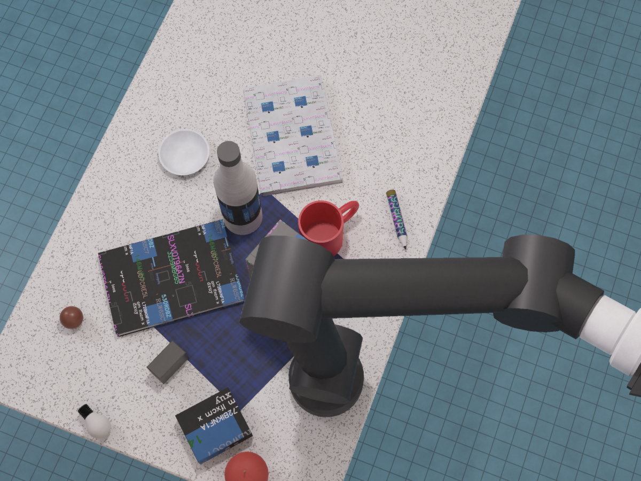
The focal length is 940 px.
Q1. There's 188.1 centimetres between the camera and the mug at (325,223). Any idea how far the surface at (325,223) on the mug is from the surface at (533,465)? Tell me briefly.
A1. I get 120.1 centimetres.

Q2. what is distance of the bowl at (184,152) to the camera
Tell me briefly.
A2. 193.7 centimetres from the camera.

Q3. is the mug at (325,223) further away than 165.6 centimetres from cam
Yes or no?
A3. Yes

